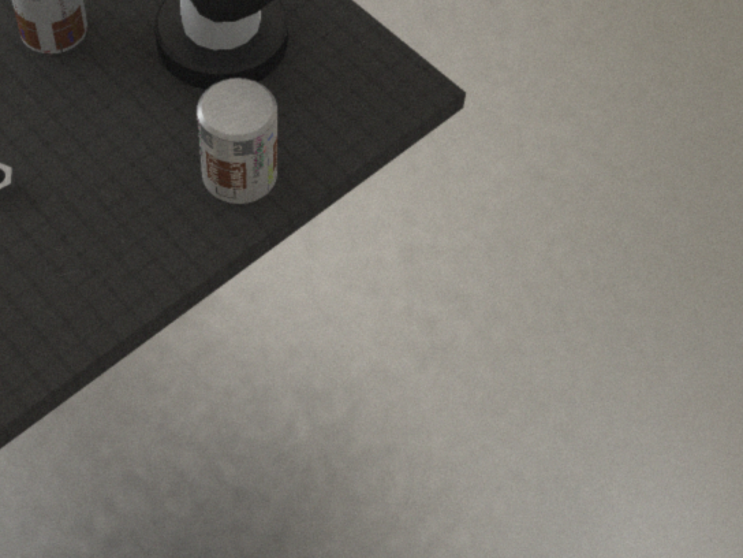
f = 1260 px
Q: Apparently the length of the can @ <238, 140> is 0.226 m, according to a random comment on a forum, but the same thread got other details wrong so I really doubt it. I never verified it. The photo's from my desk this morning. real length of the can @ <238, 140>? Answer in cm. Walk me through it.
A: Depth ~ 119.2 cm
Edges: (236, 78), (236, 203)
Apparent size = 203 - 78 = 125 px
Actual size = depth * apparent size / focal length = 119.2 * 125 / 1260 = 11.8 cm
